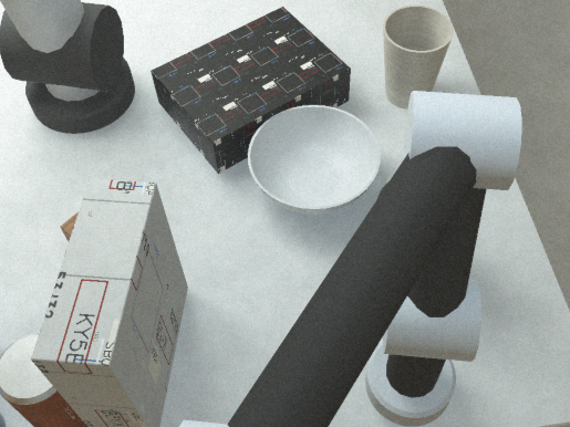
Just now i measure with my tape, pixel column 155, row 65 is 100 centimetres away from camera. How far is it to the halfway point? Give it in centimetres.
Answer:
50
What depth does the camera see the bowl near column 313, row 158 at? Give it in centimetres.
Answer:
89
